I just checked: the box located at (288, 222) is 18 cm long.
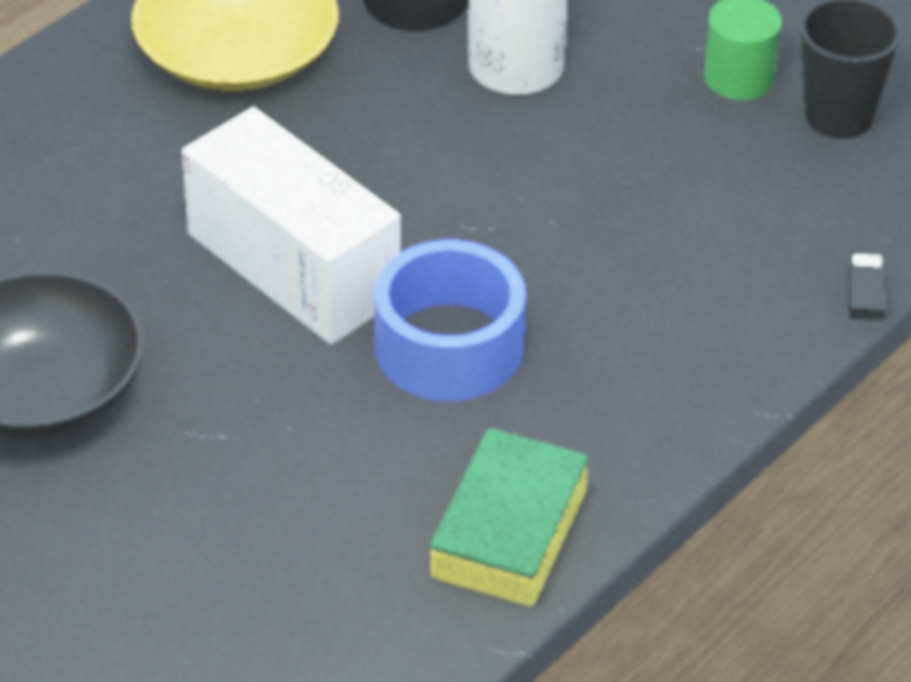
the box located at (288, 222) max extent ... 18 cm
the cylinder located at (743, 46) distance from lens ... 241 cm
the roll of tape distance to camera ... 215 cm
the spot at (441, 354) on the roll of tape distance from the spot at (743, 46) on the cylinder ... 42 cm
